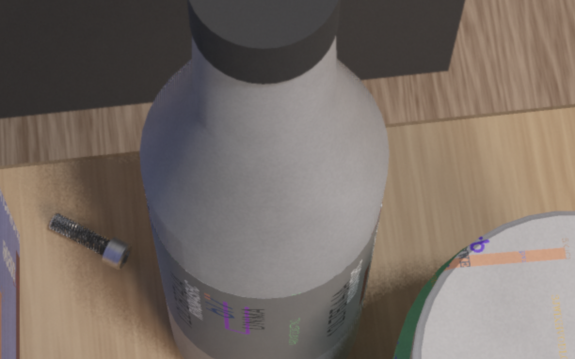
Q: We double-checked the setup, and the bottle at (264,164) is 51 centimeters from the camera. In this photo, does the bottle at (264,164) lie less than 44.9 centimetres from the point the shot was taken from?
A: Nope.
